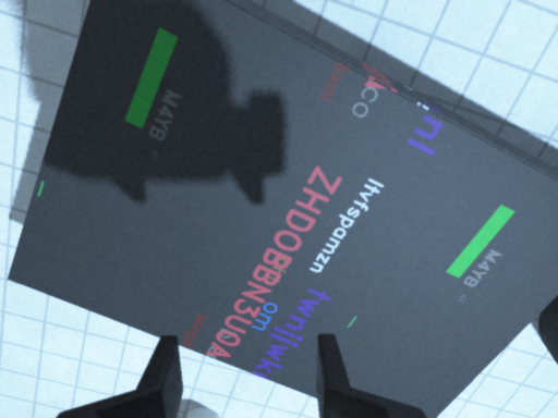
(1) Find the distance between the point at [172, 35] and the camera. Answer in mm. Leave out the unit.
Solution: 177
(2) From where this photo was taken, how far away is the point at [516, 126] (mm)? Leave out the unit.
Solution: 226
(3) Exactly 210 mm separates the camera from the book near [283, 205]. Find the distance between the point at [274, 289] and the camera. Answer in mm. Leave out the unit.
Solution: 231
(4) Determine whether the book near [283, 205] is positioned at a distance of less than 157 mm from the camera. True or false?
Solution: False.
